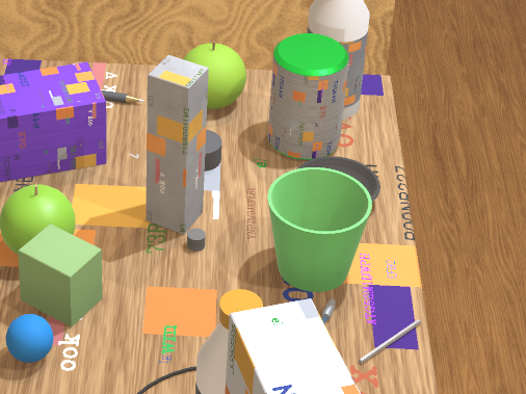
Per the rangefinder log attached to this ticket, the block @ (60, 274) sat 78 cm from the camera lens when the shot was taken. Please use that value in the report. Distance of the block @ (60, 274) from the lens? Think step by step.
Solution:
Depth ≈ 78.0 cm (your figure)
No estimate is needed, so the answer is 78.0 cm.
